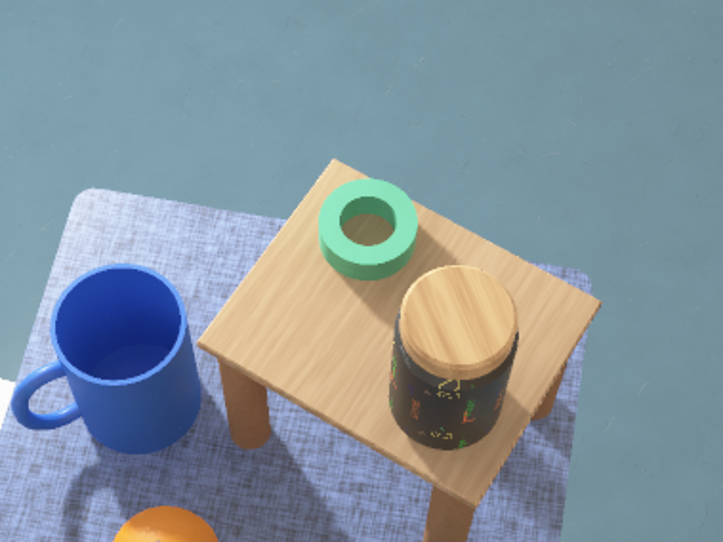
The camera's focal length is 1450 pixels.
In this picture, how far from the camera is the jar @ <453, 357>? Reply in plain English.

It's roughly 0.673 meters from the lens.

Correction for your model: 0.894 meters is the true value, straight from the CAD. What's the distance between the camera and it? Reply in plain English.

0.894 meters.

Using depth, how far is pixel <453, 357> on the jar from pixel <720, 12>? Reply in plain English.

1.895 meters

